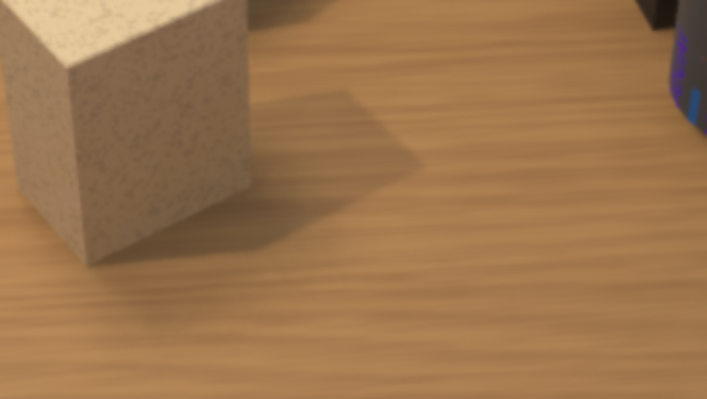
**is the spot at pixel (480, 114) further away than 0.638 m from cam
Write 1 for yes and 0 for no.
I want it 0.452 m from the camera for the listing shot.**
1

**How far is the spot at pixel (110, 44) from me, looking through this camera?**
approx. 0.782 m

